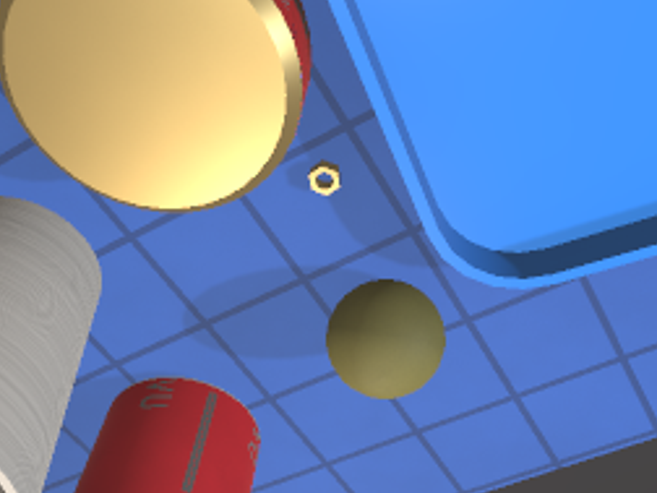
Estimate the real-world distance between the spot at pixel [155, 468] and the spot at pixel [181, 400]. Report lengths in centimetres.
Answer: Around 3.5 centimetres
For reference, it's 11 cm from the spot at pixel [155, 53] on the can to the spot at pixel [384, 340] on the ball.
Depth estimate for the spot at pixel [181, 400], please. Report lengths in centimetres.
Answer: Around 30.8 centimetres
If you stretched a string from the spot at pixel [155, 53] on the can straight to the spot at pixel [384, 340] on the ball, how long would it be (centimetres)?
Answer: 11 centimetres
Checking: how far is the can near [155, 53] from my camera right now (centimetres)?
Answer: Around 21.4 centimetres
